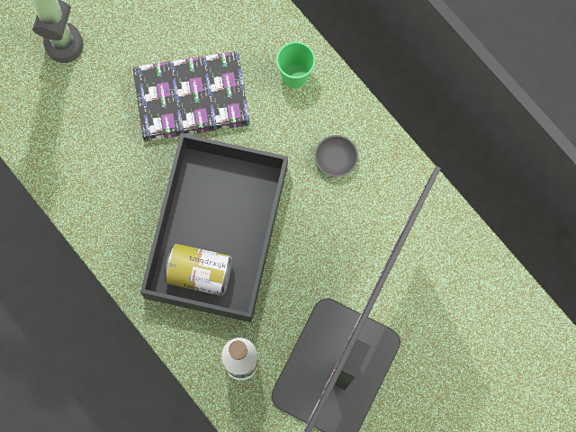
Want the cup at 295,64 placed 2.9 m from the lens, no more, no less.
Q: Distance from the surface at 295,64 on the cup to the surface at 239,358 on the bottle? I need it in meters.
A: 0.63
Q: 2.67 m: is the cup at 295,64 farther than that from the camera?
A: No
